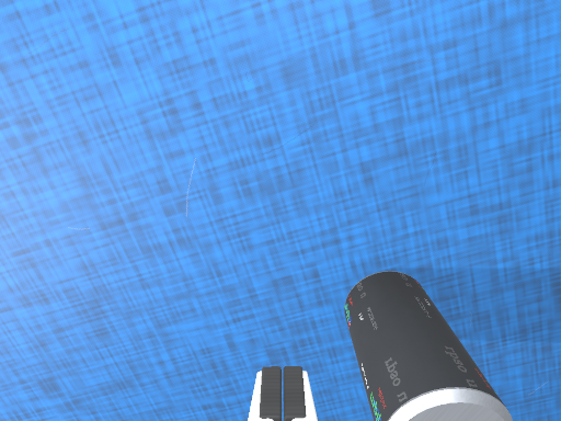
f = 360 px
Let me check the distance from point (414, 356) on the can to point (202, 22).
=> Looks like 234 mm.
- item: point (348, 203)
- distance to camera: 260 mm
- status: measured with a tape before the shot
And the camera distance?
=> I'll go with the given 260 mm.
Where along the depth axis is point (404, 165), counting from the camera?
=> Depth: 250 mm.
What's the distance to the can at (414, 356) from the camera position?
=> The camera is 190 mm from the can at (414, 356).
